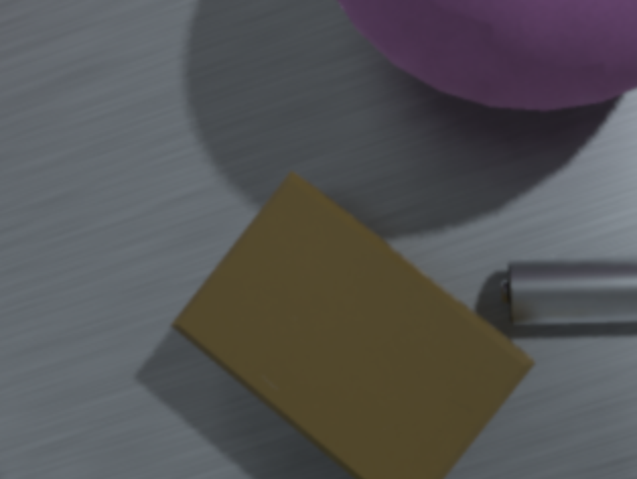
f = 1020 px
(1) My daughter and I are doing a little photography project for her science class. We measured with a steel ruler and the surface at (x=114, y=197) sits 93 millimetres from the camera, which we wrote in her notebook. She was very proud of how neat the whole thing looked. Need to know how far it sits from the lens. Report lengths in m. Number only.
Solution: 0.093
